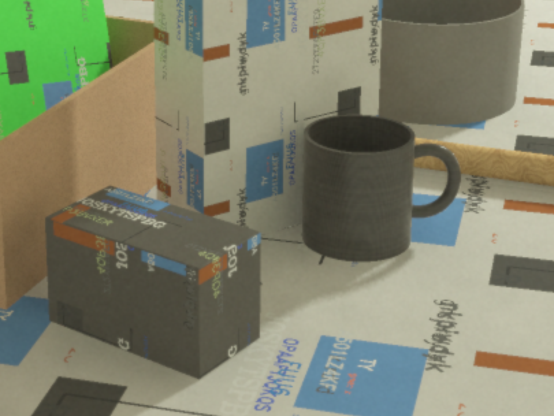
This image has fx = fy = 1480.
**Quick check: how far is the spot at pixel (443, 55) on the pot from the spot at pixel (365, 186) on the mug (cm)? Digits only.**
29.4

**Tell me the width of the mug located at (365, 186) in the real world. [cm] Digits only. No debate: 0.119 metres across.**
11.9

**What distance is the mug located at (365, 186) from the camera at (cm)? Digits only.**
106.3

